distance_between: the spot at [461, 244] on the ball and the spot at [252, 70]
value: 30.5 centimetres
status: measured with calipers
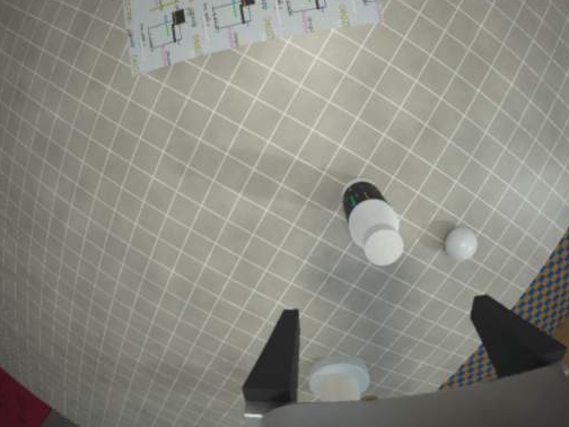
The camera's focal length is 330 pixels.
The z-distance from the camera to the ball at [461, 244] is 34.1 centimetres.
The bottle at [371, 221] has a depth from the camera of 25.6 centimetres.
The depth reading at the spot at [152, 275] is 43 centimetres.
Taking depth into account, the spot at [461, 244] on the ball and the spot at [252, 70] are 30.5 centimetres apart.
